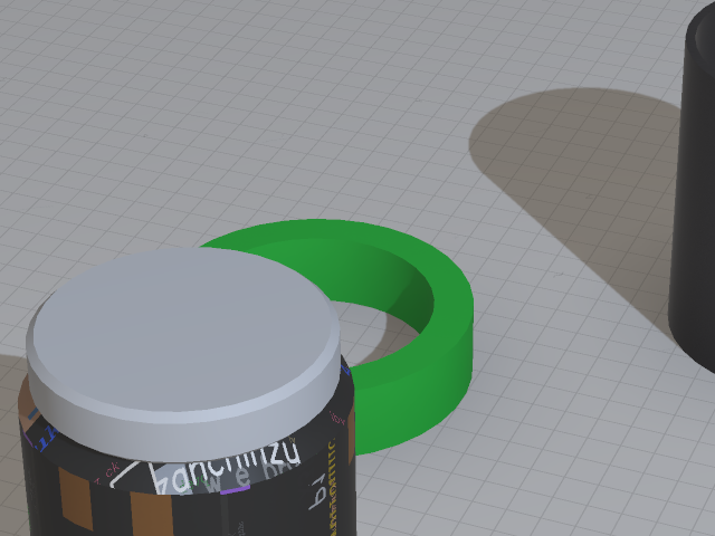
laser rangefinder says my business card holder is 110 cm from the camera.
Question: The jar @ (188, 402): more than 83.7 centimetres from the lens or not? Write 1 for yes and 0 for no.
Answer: 0

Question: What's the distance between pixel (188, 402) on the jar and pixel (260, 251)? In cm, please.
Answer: 24 centimetres

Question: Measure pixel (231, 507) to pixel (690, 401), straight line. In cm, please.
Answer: 23.5 centimetres

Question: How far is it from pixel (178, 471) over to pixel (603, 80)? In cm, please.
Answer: 41.6 centimetres

